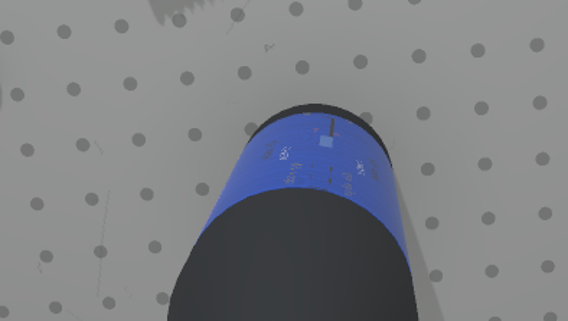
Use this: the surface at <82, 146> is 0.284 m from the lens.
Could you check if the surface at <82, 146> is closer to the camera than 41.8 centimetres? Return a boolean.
True
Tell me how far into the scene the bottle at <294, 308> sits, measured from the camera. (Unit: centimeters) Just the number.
14.6
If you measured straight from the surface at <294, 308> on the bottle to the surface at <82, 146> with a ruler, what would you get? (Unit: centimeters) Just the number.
15.6
